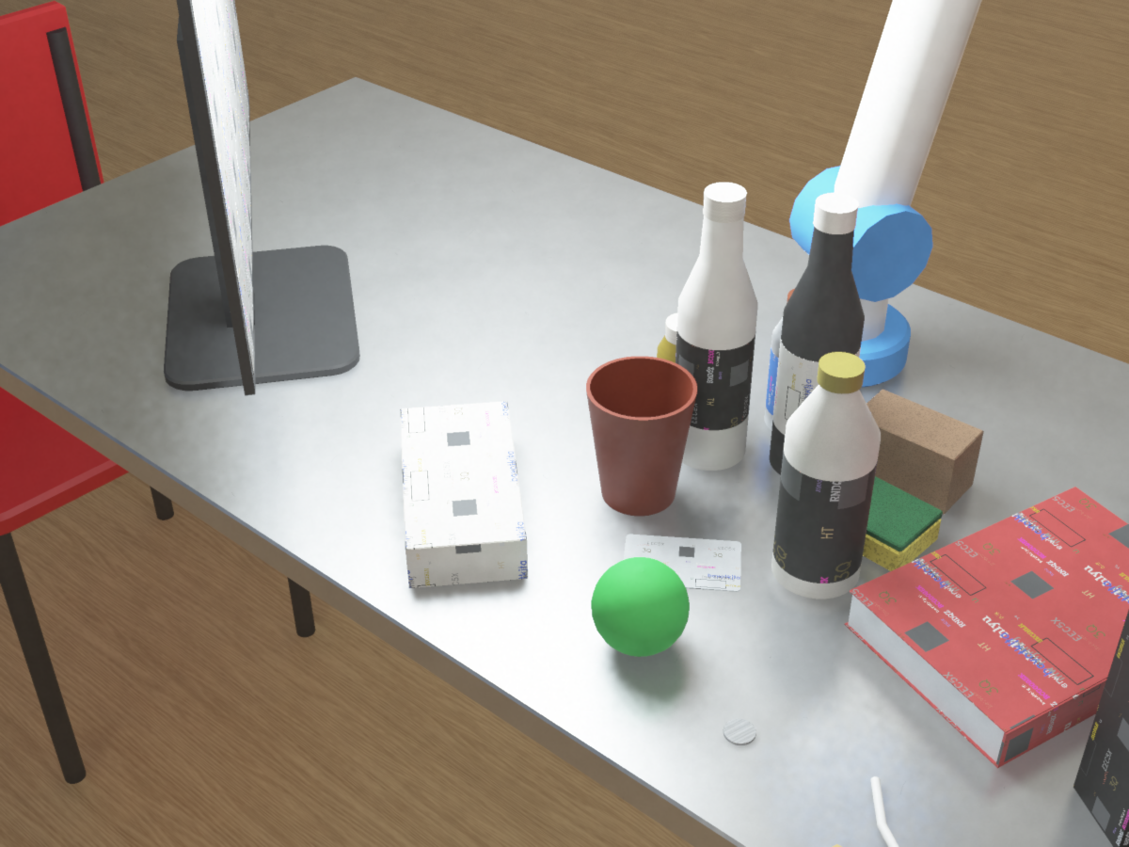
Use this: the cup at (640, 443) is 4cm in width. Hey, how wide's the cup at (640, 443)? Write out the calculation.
Physical size: about 4.0 cm (given)
There's nothing to calculate: the width is 4.0 cm.
